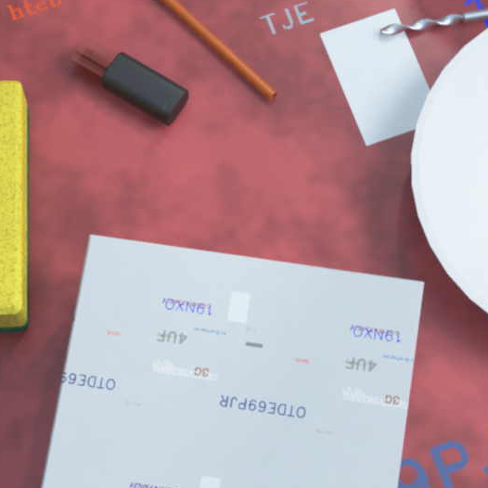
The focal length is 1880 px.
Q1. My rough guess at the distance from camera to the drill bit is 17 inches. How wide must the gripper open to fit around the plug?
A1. 0.6 inches

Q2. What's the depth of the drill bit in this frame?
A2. 28.8 inches

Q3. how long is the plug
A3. 1.9 inches

